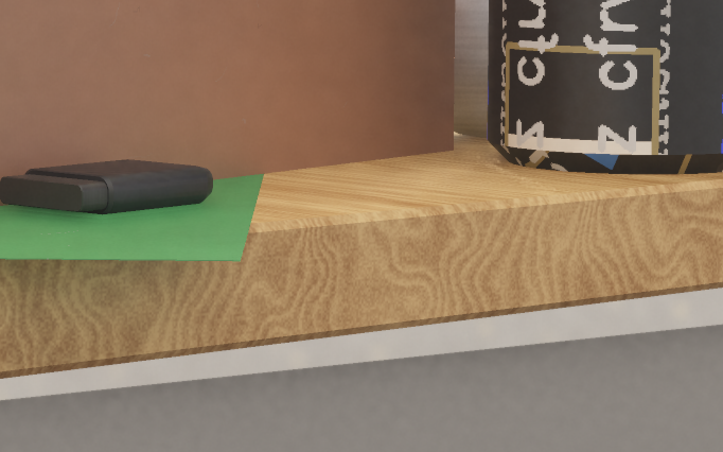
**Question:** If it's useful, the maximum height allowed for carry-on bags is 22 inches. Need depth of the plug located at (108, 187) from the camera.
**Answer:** The camera is 31.4 inches from the plug located at (108, 187).

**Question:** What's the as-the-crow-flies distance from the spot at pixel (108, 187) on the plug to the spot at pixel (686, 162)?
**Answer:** 7.4 inches

